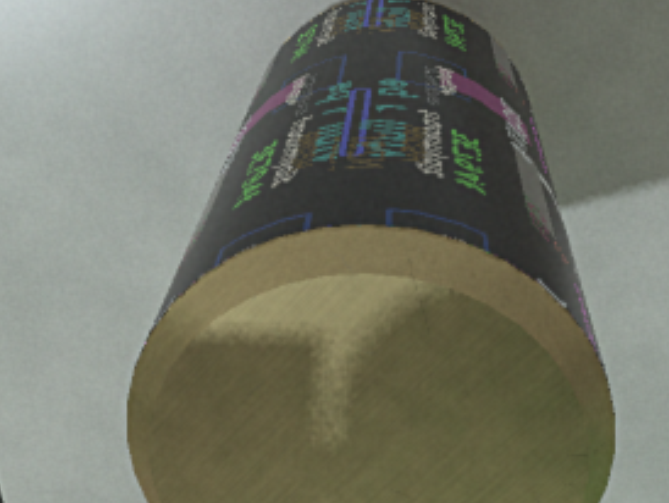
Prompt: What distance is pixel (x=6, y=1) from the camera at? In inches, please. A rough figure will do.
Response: 9 inches.

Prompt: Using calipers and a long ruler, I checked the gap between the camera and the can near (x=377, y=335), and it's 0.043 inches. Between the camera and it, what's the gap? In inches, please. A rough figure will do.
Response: About 5 inches, going by the photo. Is 0.043 inches a typo?

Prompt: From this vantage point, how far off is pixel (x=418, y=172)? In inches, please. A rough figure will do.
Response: 6 inches.

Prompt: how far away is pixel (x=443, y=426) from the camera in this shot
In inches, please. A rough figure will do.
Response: 5 inches.

